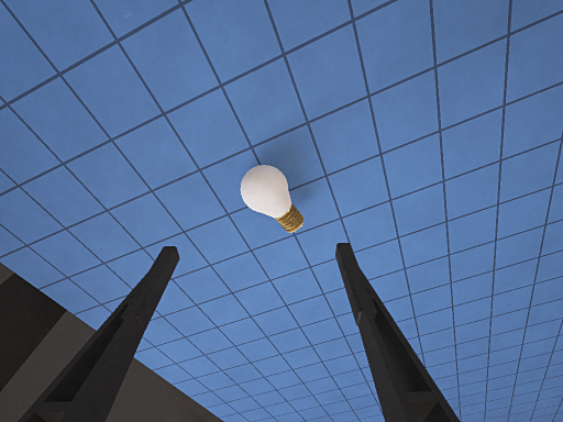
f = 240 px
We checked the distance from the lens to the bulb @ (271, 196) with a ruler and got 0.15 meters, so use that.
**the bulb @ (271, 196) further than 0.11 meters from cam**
Yes.

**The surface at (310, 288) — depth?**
0.24 meters.

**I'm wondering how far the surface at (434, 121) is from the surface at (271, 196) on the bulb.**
0.12 meters.

